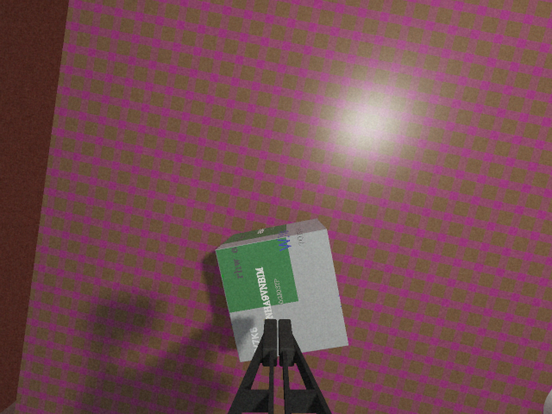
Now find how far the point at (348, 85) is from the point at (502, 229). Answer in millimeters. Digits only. 223
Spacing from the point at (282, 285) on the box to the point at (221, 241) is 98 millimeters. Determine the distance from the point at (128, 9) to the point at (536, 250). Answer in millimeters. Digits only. 483
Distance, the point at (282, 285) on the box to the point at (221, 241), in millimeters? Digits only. 98
